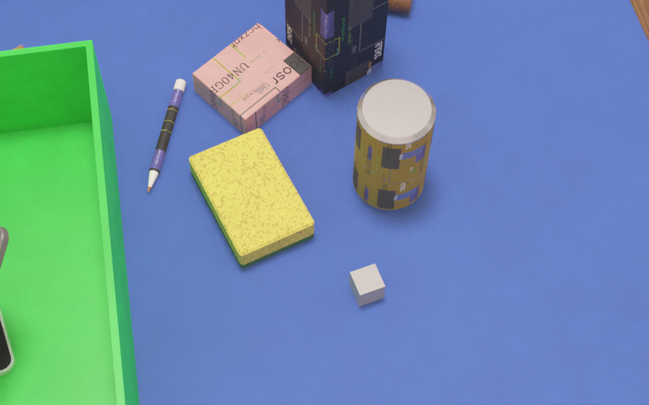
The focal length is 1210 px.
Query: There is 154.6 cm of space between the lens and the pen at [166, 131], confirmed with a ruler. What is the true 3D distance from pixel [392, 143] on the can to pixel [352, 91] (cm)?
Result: 24.7 cm
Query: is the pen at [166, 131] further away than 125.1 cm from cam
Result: yes
